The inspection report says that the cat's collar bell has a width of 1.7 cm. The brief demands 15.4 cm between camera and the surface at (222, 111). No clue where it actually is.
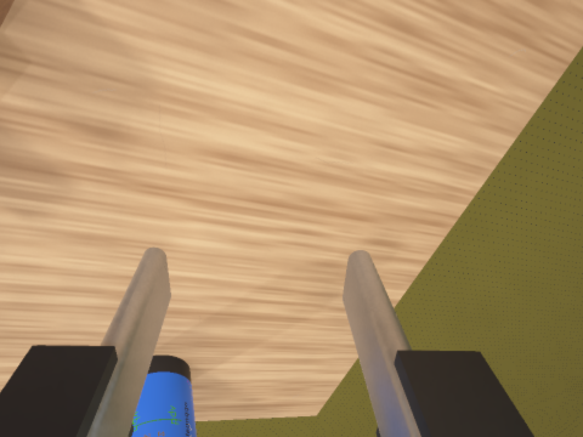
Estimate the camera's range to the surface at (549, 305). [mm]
2100 millimetres
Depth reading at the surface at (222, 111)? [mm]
194 millimetres
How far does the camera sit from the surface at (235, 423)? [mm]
1945 millimetres
